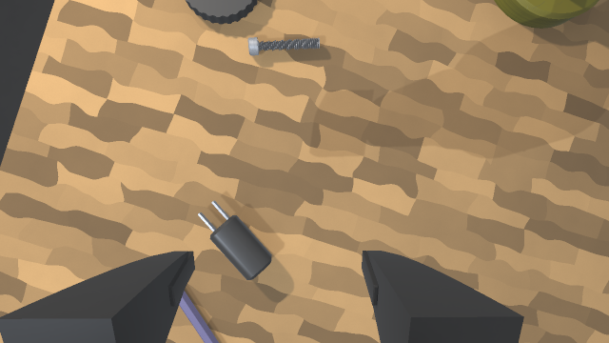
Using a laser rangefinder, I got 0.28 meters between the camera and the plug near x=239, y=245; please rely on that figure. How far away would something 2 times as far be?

0.56 meters

